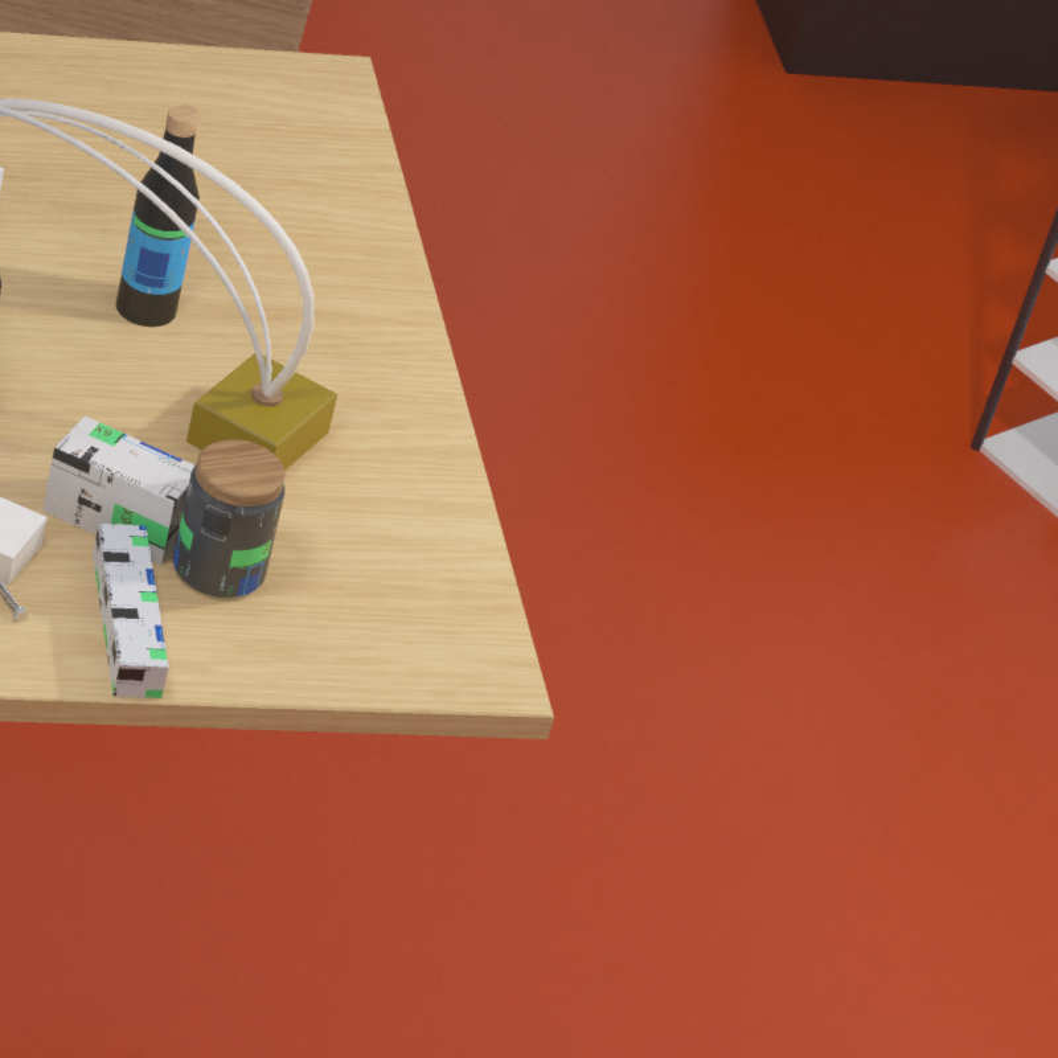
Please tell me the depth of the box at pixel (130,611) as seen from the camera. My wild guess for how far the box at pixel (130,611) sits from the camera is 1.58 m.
About 3.56 m.

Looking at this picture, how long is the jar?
About 0.14 m.

